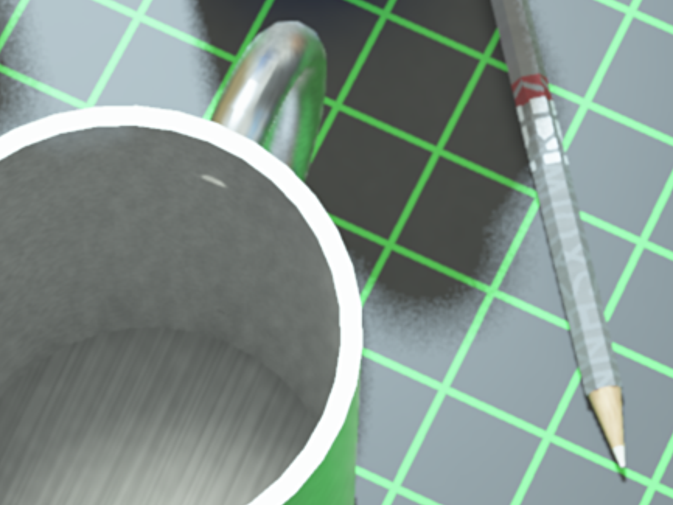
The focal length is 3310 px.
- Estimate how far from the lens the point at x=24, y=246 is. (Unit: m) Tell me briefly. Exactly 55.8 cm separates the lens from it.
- Using the given value, 0.558 m.
